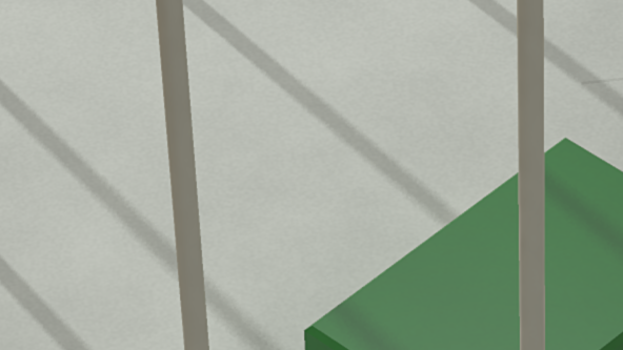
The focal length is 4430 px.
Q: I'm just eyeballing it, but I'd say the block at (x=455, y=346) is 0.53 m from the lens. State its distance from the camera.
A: 0.679 m
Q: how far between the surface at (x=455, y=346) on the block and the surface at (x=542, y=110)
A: 0.113 m
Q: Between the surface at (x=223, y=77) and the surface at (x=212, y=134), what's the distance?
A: 0.015 m
